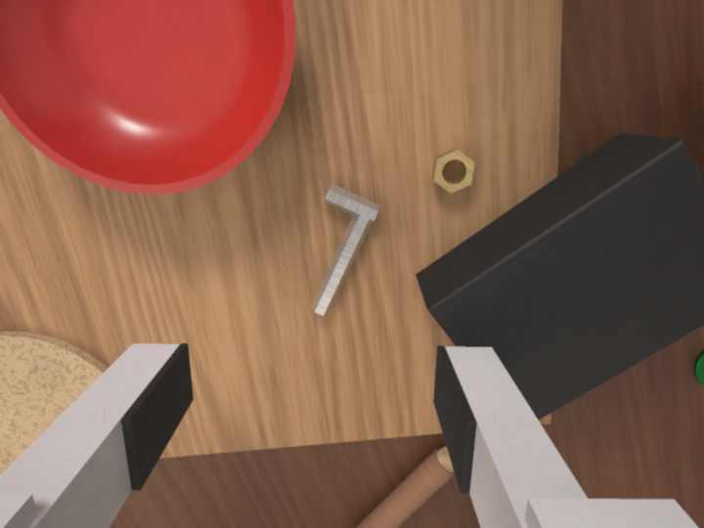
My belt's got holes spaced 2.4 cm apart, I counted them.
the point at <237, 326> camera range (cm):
18.5
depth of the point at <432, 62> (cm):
15.2
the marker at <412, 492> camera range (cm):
19.8
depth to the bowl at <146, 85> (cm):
15.2
